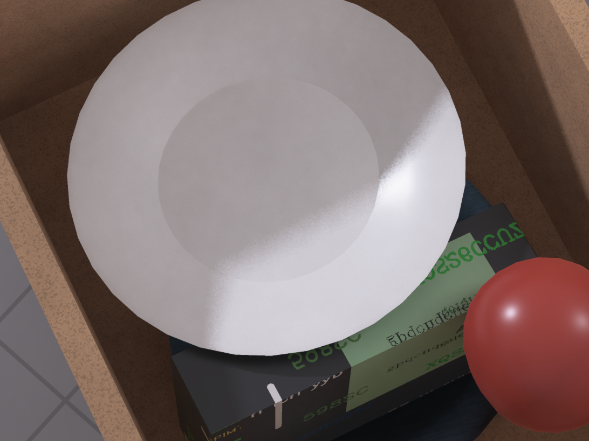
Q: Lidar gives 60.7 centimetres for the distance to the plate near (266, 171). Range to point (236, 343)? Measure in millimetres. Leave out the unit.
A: 572
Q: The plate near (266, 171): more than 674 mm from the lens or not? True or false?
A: false
